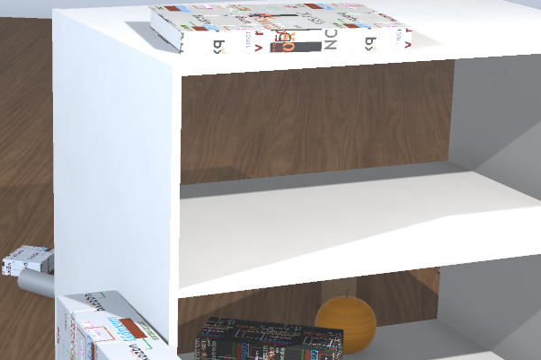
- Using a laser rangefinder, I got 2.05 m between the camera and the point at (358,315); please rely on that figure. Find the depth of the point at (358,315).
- It's 2.05 m away.
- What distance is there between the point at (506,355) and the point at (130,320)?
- Straight line: 0.64 m.
